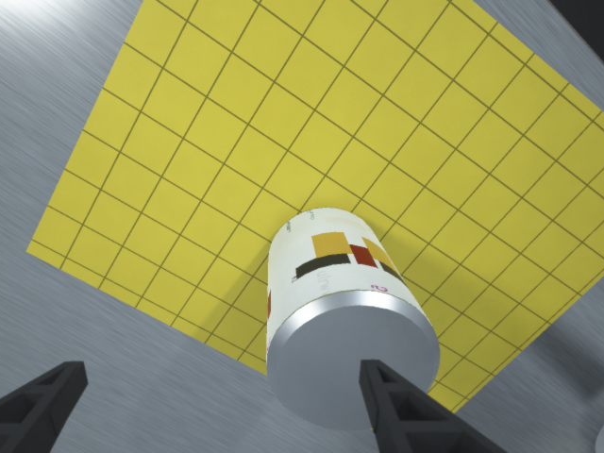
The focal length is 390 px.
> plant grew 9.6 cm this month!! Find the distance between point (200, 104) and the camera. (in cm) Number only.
22.6
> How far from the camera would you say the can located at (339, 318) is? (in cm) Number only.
15.6
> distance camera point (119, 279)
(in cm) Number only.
26.4
